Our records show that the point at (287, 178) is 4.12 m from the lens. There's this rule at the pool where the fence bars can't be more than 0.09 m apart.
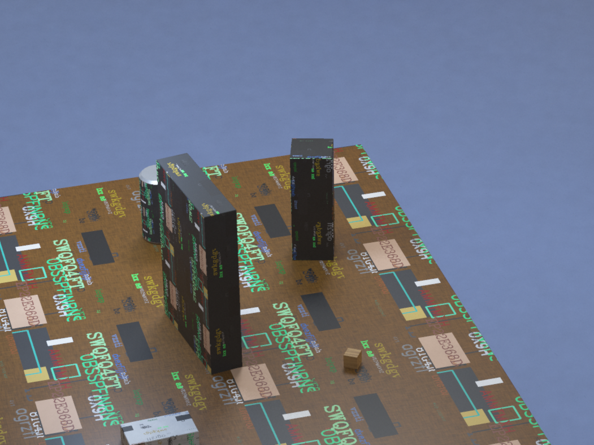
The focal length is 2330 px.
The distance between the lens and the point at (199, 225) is 3.47 m.
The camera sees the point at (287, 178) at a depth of 4.12 m.
